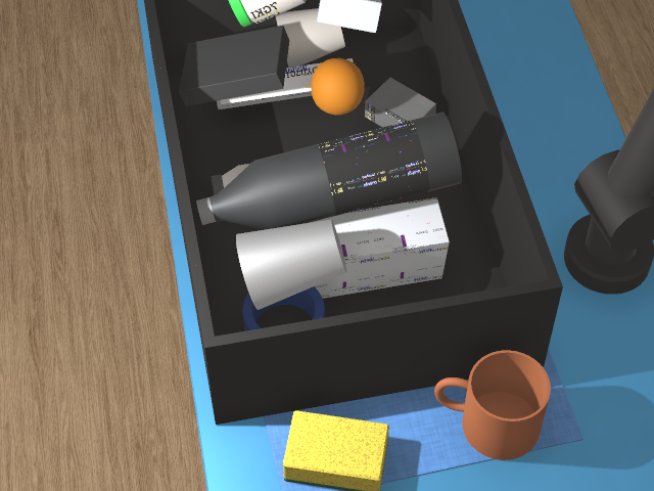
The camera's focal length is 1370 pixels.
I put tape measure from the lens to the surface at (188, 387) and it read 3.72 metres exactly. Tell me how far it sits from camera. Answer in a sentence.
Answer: The surface at (188, 387) is at a depth of 3.72 metres.
